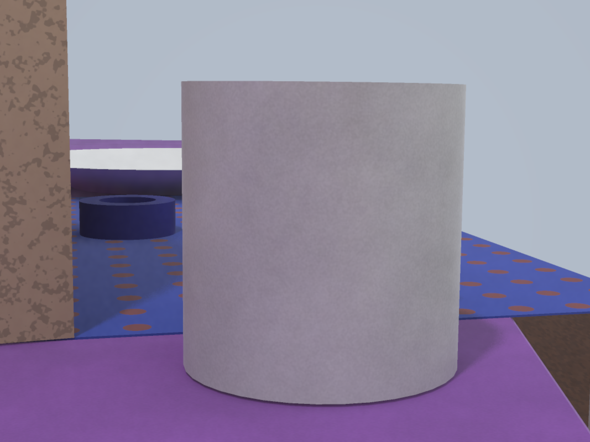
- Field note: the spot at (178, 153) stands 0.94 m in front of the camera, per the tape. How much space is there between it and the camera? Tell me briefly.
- The camera is 0.94 m from the spot at (178, 153).
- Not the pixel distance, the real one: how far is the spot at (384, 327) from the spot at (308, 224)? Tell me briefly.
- Straight line: 0.034 m.
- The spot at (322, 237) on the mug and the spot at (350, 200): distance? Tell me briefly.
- It comes to 0.012 m.
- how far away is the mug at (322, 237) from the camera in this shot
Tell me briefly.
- The camera is 0.242 m from the mug at (322, 237).
